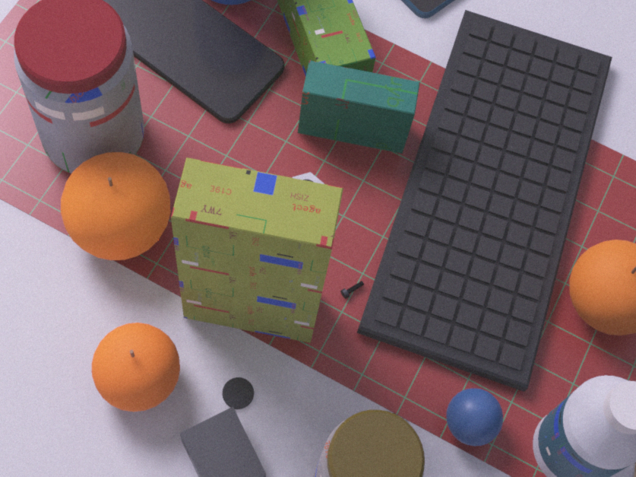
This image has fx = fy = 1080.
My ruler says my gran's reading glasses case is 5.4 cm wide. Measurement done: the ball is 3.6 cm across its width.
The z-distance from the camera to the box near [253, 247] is 60 cm.
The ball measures 3.6 cm across.
